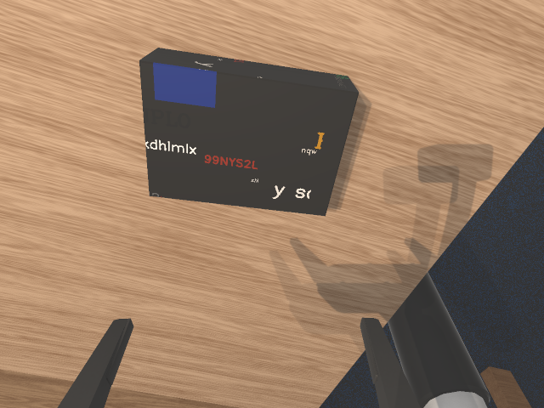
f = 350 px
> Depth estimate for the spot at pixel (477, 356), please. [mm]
1851 millimeters
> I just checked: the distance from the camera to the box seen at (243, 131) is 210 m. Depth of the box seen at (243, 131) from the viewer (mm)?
I think there's been a mix-up: it looks like 209 millimeters, not 210 m.
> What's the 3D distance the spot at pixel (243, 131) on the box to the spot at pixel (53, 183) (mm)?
170 millimeters
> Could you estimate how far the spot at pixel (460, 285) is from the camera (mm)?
1545 millimeters
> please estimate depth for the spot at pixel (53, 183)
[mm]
275 millimeters
